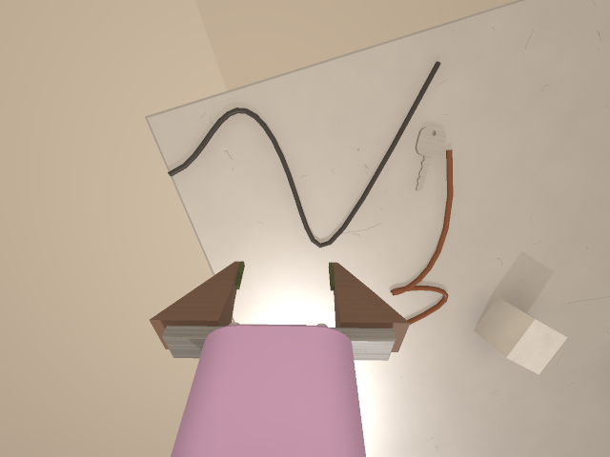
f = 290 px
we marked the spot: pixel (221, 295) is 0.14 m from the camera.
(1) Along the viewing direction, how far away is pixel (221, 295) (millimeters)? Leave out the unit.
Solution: 140
